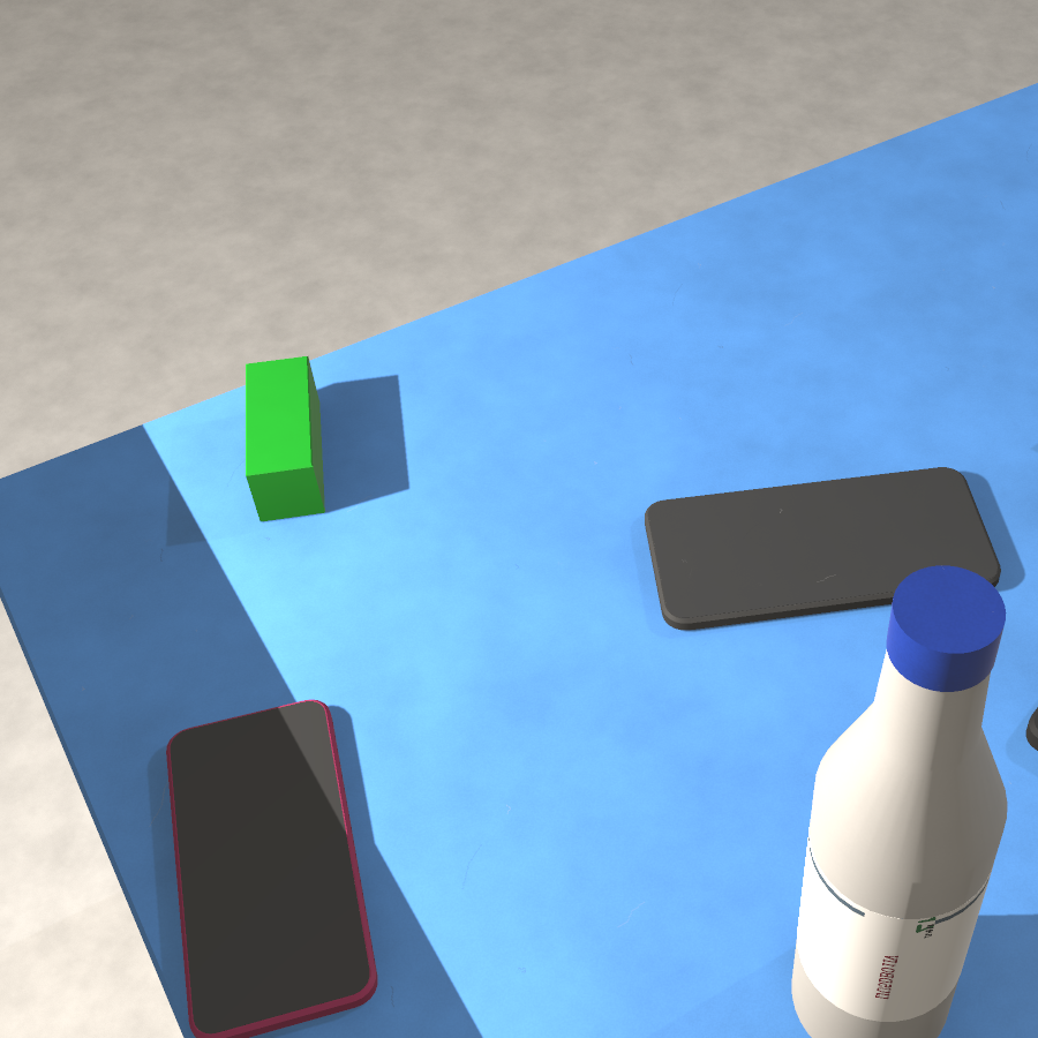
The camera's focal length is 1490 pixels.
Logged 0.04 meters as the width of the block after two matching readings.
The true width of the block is 0.04 meters.
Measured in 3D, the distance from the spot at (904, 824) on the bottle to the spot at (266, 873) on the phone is 0.32 meters.
